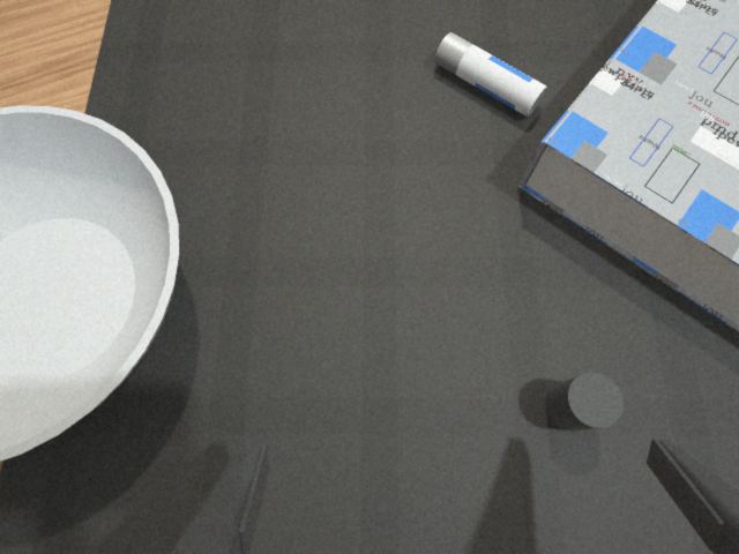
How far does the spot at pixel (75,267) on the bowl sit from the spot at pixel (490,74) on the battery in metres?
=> 0.19
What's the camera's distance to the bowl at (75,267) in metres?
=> 0.2
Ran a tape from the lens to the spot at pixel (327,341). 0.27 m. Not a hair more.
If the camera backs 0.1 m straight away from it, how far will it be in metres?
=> 0.37
